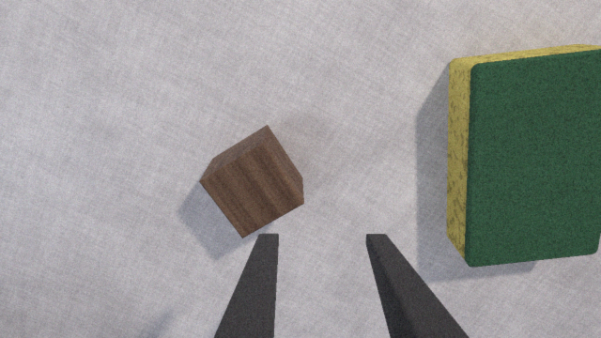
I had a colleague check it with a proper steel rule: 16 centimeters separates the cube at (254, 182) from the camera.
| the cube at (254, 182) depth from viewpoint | 16 centimeters |
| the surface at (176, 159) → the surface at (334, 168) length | 7.5 centimeters |
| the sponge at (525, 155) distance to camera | 16.1 centimeters |
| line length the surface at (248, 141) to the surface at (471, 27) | 10.7 centimeters |
